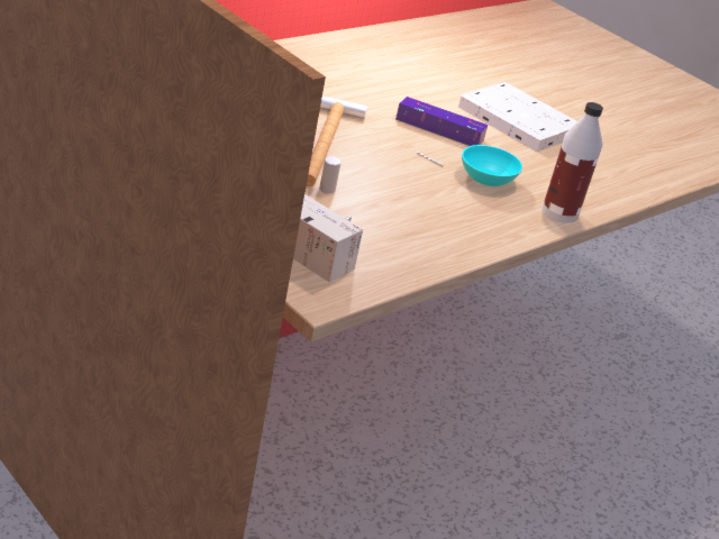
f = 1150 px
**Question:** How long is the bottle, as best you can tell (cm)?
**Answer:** I'd say 23cm.

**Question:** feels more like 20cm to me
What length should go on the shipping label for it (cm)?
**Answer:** close to 23cm

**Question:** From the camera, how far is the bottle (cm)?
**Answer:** It's roughly 202cm from the lens.

